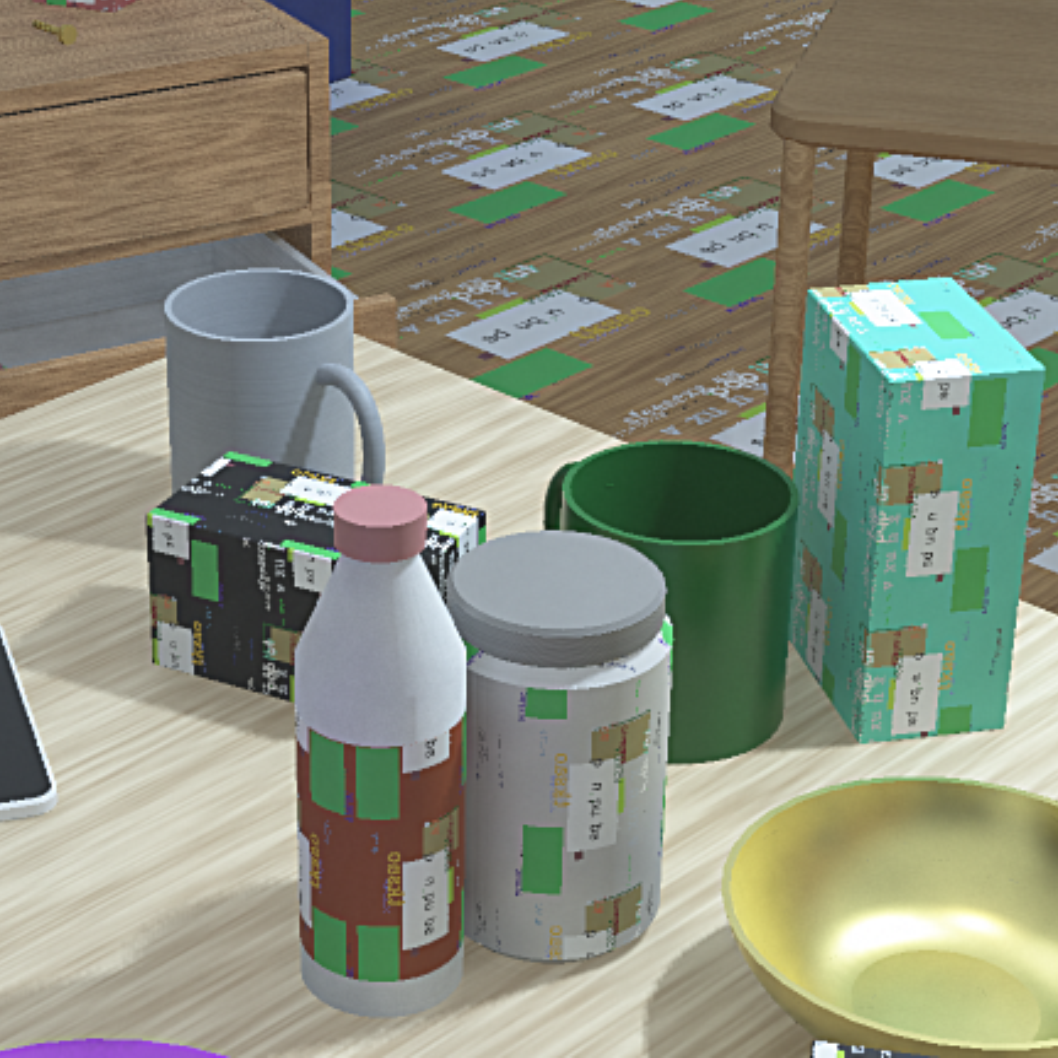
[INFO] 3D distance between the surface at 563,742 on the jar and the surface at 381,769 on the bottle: 6.6 centimeters.
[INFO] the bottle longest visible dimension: 18.7 centimeters.
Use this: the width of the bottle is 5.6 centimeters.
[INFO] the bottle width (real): 5.6 centimeters.
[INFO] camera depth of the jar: 90 centimeters.
